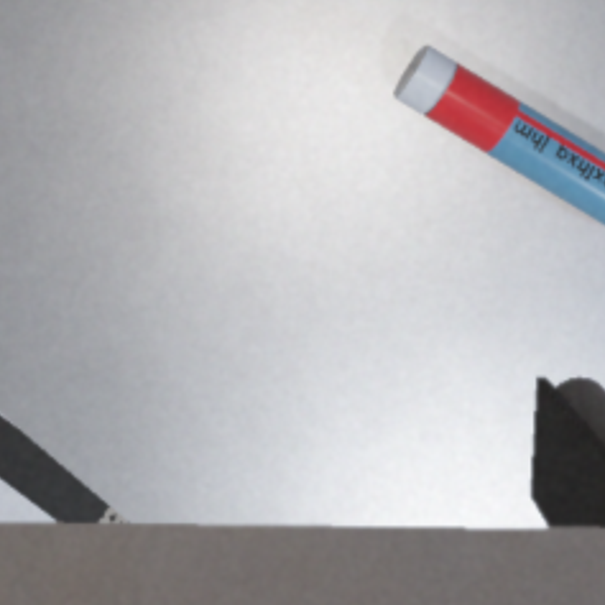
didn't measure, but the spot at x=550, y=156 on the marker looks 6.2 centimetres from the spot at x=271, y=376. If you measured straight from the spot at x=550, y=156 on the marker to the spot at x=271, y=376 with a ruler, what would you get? About 10.4 centimetres apart.
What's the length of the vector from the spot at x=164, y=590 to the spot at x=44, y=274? Close to 19.5 centimetres.
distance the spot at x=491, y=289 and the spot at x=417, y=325 Close to 2.4 centimetres.
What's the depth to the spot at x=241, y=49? I'd say 23.6 centimetres.
